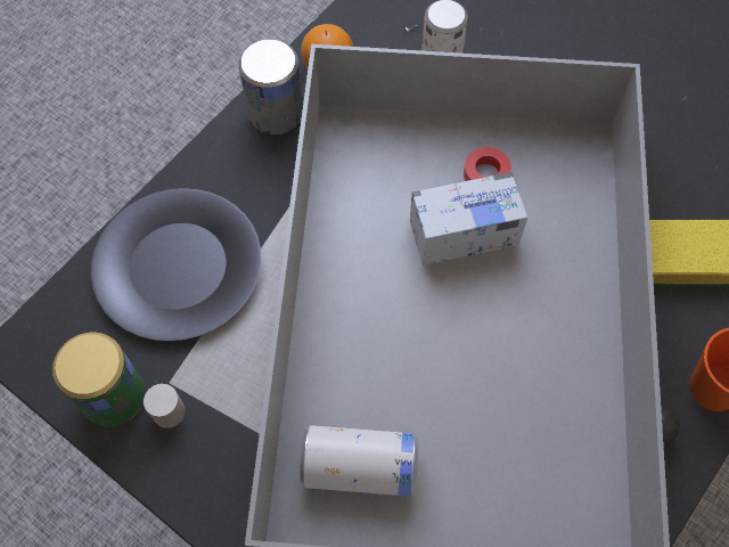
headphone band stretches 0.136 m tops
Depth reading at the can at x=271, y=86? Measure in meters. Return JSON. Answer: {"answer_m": 1.115}
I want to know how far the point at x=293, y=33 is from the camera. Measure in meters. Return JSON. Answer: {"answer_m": 2.351}
